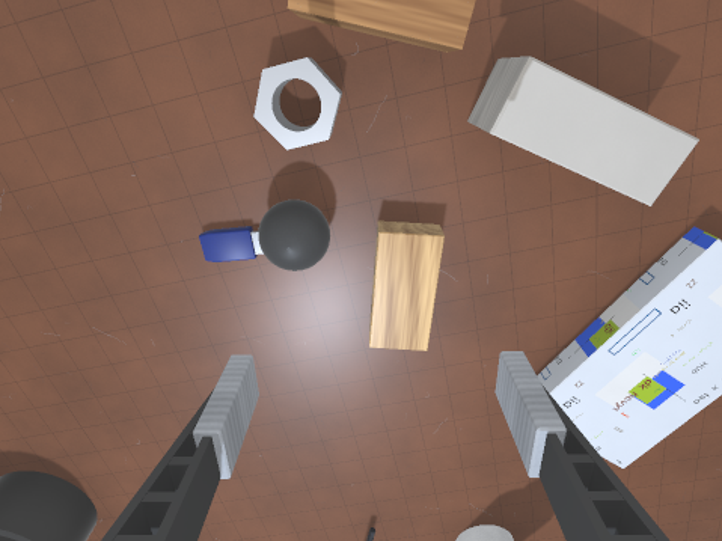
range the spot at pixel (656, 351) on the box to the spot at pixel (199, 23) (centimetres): 32
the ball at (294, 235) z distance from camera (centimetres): 22
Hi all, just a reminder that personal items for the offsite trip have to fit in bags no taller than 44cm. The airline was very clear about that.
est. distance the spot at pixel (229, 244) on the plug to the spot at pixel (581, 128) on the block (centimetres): 19
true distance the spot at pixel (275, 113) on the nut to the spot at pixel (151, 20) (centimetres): 8
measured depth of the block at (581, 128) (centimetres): 19
